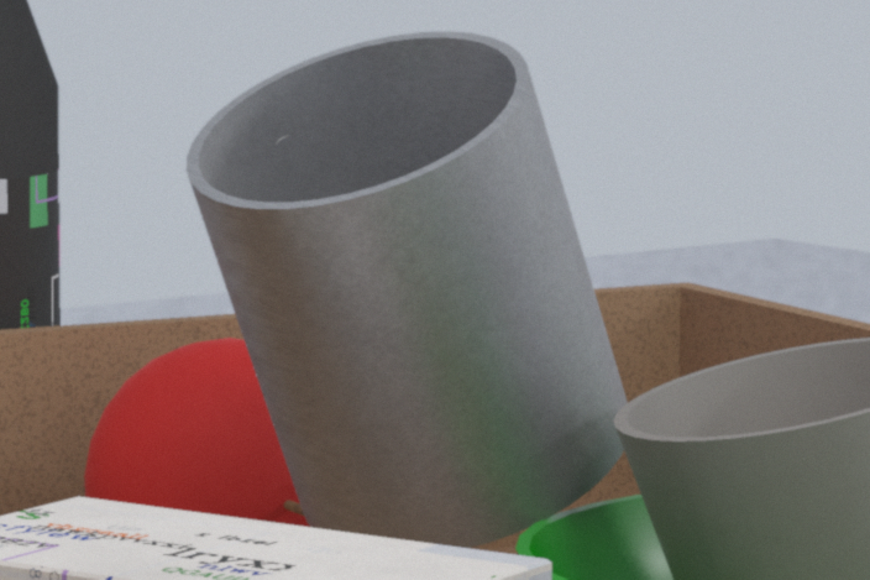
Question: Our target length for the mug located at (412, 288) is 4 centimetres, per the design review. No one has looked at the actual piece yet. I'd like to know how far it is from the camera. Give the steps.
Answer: Real span ≈ 12.4 cm
Edge pixels: (334, 51), (497, 539)
Apparent span = sqrt((497 - 334)^2 + (539 - 51)^2) = 515 px
Focal length ≈ 4170 px
Distance from the camera = focal length * real span / apparent span = 4170 * 12.4 / 515 = 100.4 cm
